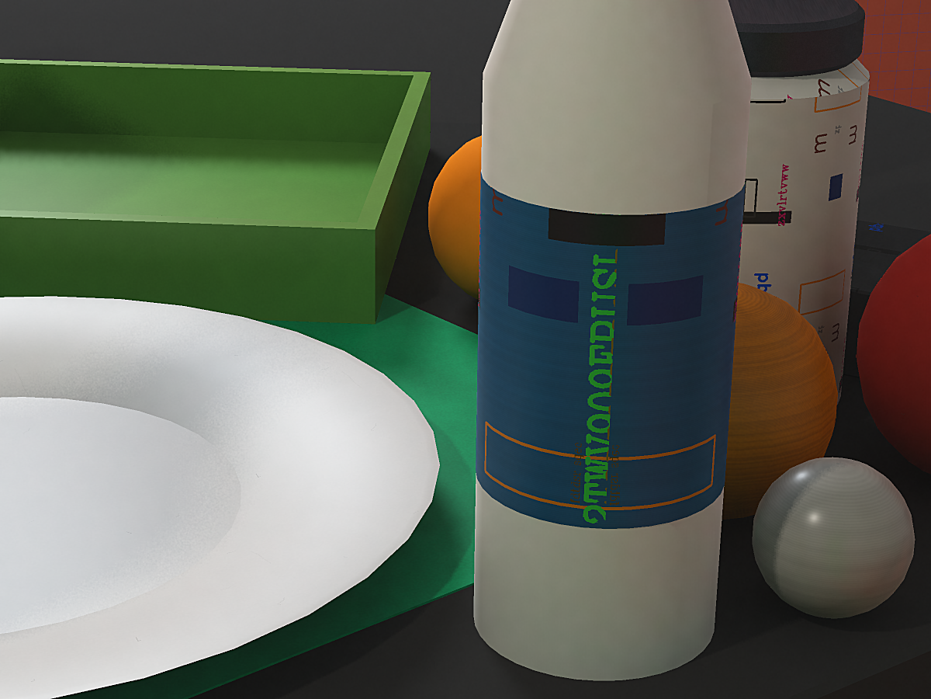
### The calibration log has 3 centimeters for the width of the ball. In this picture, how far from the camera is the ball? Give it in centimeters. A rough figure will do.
37 centimeters

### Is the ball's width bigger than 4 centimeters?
No

